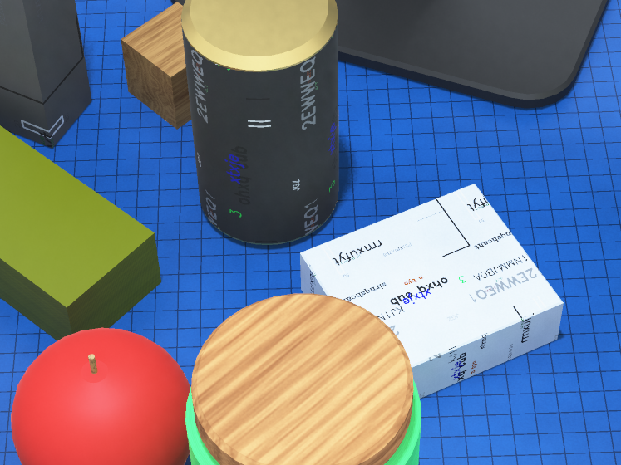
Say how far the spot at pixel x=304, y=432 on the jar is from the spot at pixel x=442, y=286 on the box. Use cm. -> About 20.1 centimetres apart.
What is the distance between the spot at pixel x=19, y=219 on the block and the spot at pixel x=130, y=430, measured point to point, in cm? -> 14.2 centimetres or so.
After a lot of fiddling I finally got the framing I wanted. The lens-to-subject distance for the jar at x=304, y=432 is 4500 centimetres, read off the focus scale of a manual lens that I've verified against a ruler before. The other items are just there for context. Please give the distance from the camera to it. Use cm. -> I think there's been a mix-up: it looks like 54.2 centimetres, not 4500 centimetres.
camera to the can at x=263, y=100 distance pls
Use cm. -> I'd say 70.3 centimetres.
